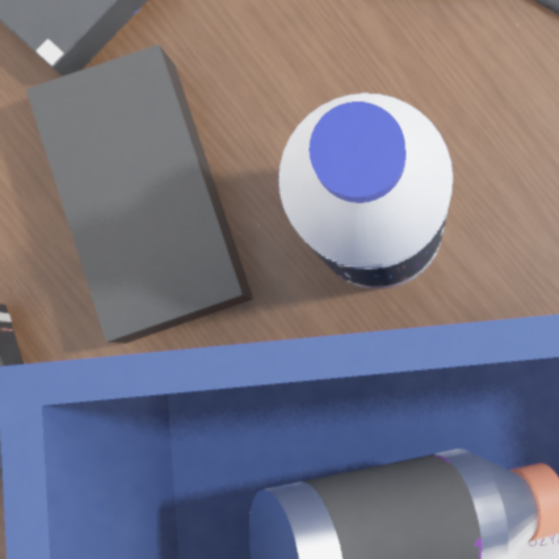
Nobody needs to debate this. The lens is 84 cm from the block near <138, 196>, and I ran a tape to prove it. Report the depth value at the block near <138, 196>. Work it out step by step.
Depth = 84.0 cm (your figure)
No estimate is needed, so the answer is 84.0 cm.
